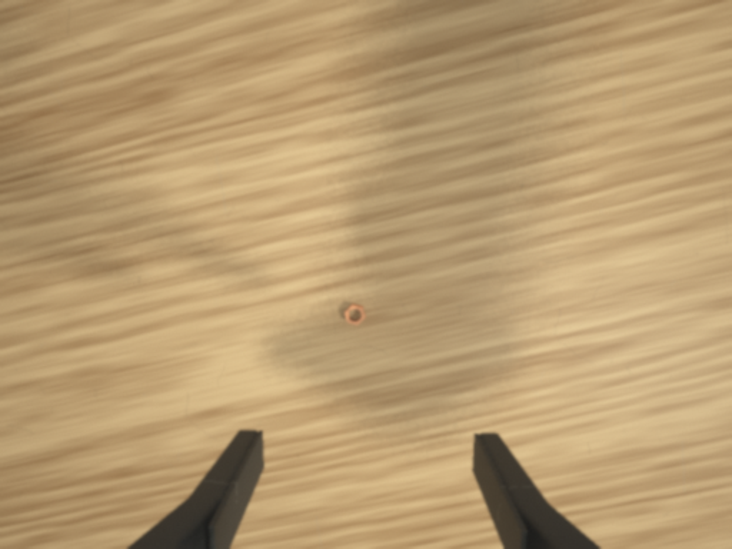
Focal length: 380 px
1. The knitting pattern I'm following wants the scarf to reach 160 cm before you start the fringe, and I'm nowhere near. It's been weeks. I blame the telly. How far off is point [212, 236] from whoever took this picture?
approx. 20.2 cm
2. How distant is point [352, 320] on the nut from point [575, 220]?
approx. 12.6 cm
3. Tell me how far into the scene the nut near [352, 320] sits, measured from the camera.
approx. 20.1 cm
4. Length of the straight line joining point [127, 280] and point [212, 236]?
approx. 5.3 cm
